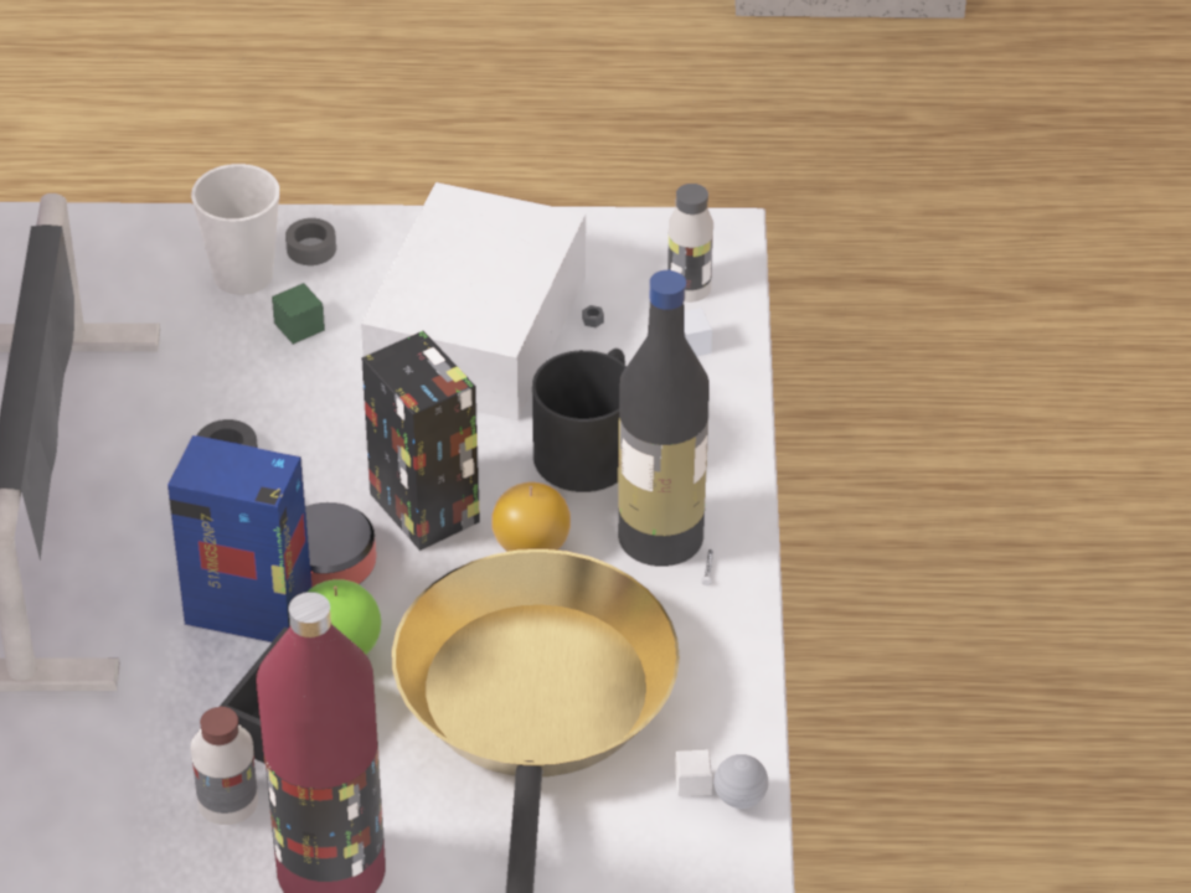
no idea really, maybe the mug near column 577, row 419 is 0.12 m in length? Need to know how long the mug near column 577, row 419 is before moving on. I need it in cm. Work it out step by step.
Distance ≈ 298.6 cm
Edges: (579, 350), (579, 491)
Span in pixels = 491 - 350 = 141 px
Focal length ≈ 3350 px
True span = distance · span in pixels / focal length = 298.6 · 141 / 3350 = 12.6 cm
